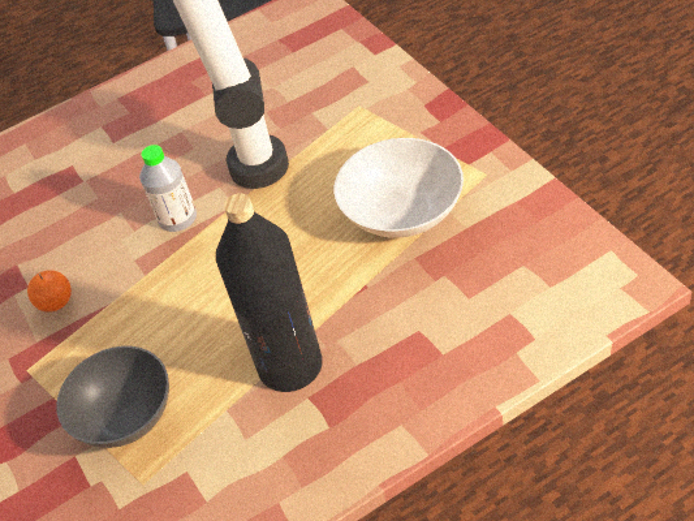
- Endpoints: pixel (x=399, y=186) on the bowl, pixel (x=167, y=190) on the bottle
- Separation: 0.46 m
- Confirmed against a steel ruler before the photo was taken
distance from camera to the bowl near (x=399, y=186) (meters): 2.01
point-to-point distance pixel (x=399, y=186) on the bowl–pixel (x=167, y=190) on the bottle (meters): 0.46
